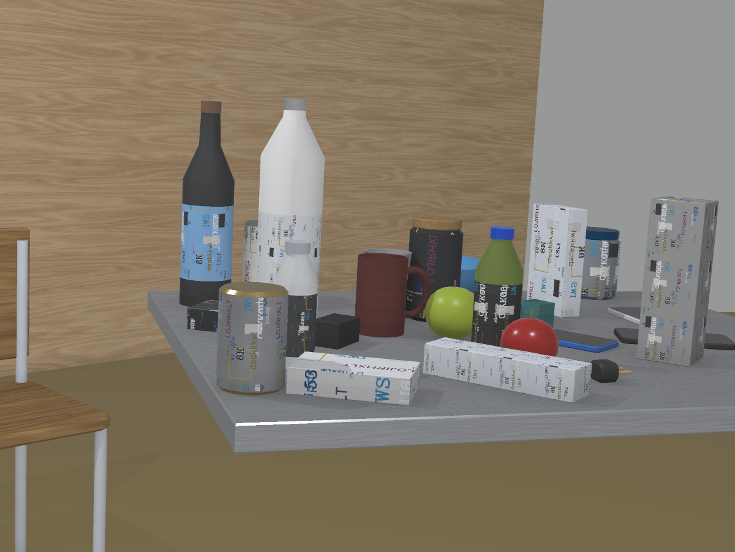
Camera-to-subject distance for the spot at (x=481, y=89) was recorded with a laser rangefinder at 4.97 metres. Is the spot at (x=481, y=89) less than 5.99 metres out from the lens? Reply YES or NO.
YES
